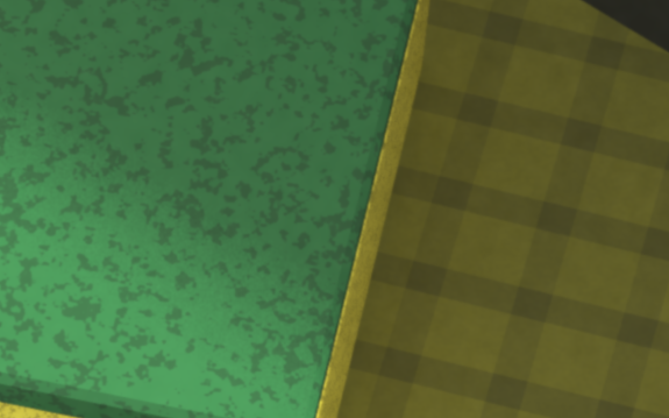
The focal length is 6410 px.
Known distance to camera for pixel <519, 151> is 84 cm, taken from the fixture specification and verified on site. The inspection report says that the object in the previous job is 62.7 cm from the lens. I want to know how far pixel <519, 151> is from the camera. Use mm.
840 millimetres.

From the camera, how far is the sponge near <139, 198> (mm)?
783 millimetres.

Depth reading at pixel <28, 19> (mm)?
798 millimetres.

